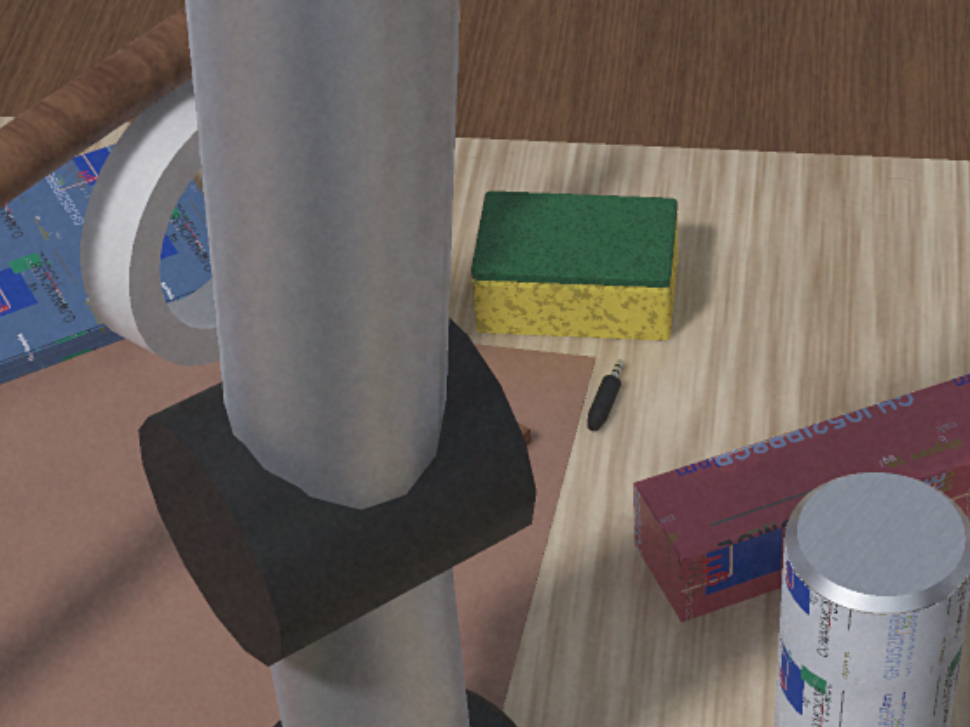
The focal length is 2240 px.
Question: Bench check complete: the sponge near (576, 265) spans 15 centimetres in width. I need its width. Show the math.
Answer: Physical size = 15.0 cm (your figure)
There's nothing to calculate: the width is 15.0 cm.
